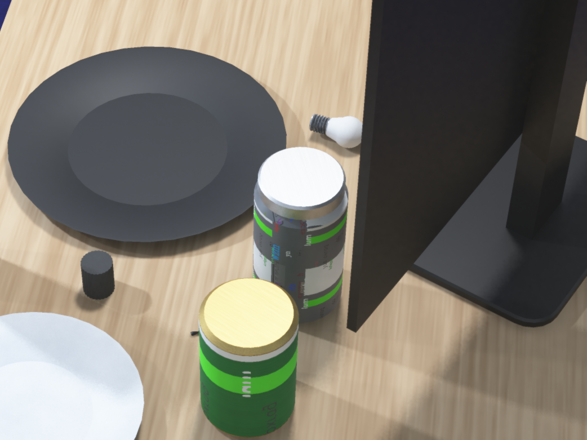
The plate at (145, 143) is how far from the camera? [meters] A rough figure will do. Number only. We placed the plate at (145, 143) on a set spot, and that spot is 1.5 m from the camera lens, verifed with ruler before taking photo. 1.5
